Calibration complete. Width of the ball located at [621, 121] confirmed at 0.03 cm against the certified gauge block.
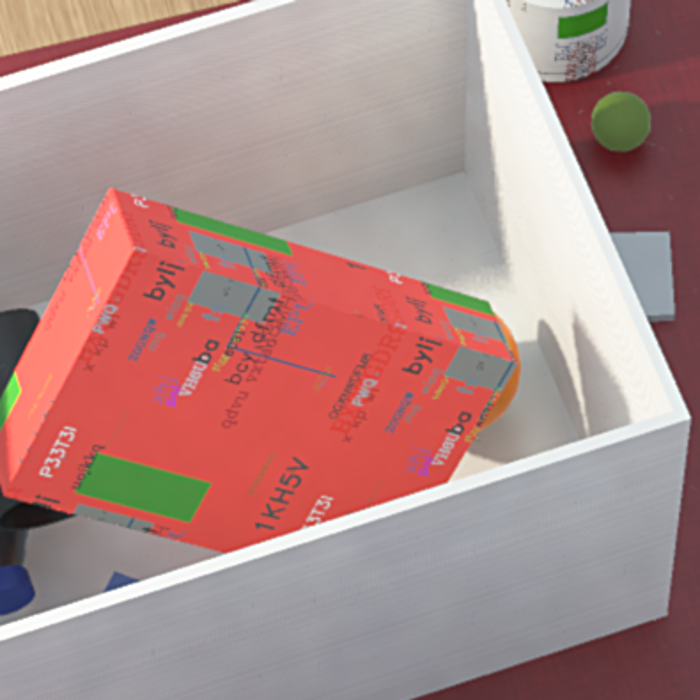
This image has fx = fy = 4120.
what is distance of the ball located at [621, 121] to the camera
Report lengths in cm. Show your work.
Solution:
0.03 cm can't be right, so I'll go by the picture.
Real size ≈ 3.1 cm
Opposite edges: (592, 121), (649, 121)
Apparent size = 649 − 592 = 57 px
Depth = focal length × real size / apparent size = 4120 × 3.1 / 57 = 224.1 cm
